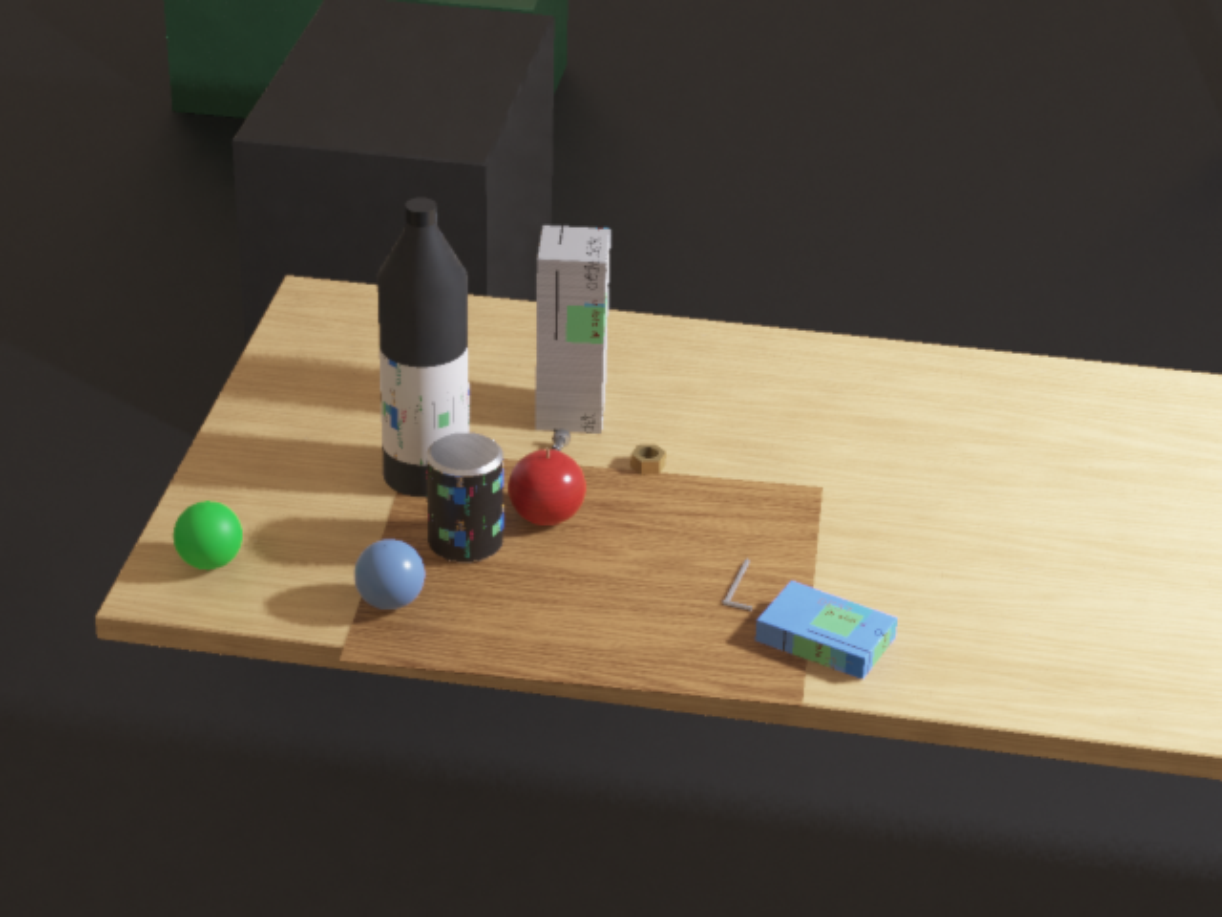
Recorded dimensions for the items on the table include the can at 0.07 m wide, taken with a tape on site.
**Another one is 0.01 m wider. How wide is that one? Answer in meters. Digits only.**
0.08

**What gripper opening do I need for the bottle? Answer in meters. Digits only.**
0.08

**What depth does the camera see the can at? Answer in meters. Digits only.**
2.35

